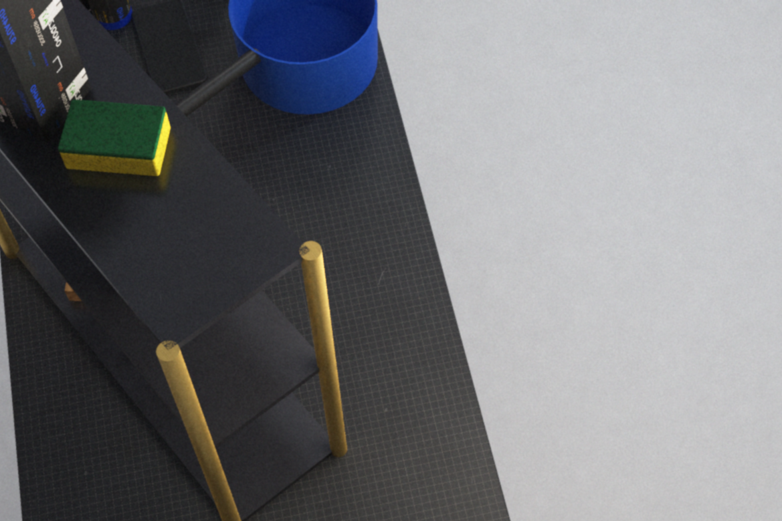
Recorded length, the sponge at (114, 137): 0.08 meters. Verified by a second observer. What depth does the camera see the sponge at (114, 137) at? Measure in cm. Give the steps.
Actual size: about 8.0 cm (from the question)
Opposite edges: (62, 133), (167, 141)
Apparent size = sqrt((167 - 62)^2 + (141 - 133)^2) = 105 px
Focal length: about 1340 px
Depth = focal length * actual size / apparent size = 1340 * 8.0 / 105 = 102.1 cm
